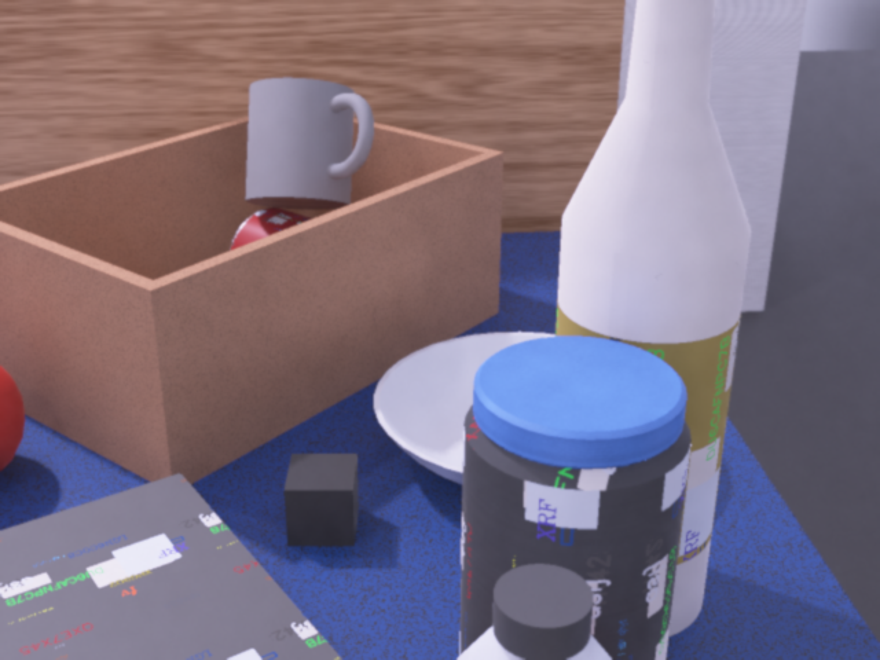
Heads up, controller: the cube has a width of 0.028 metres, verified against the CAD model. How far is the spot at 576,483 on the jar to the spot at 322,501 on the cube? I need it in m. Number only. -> 0.163
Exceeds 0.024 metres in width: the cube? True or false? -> True.
